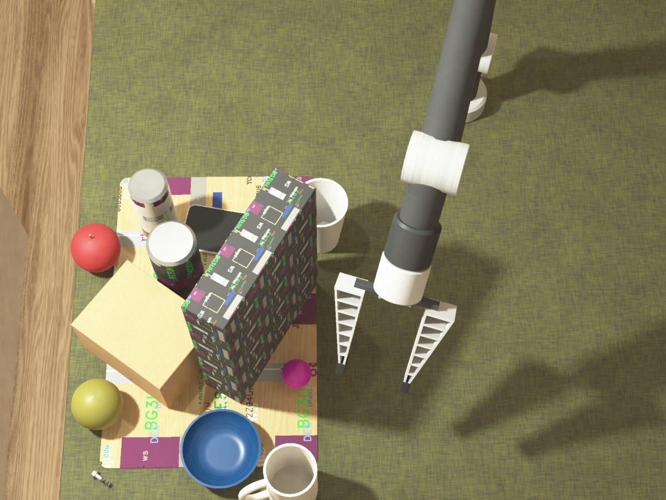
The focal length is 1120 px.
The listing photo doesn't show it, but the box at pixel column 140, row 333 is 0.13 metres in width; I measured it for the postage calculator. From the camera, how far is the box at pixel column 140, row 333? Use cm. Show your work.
Actual size ≈ 13.0 cm (your figure)
Endpoints: (96, 295), (198, 370)
Apparent size = √((198 - 96)² + (370 - 295)²) = 127 px
Distance = focal length × actual size / apparent size = 1120 × 13.0 / 127 = 114.6 cm
